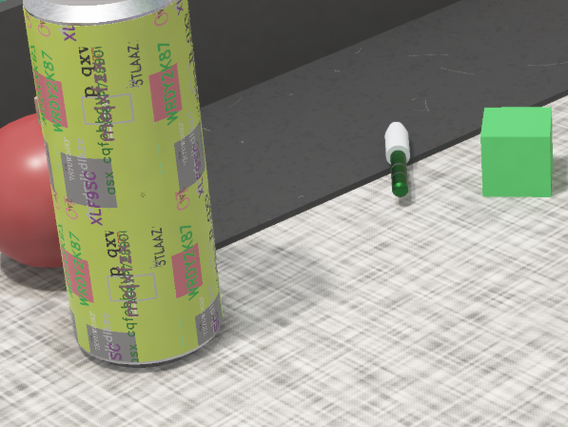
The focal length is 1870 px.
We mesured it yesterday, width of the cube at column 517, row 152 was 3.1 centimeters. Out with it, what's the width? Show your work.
Actual span = 3.1 cm (as stated)
No estimate is needed, so the answer is 3.1 cm.
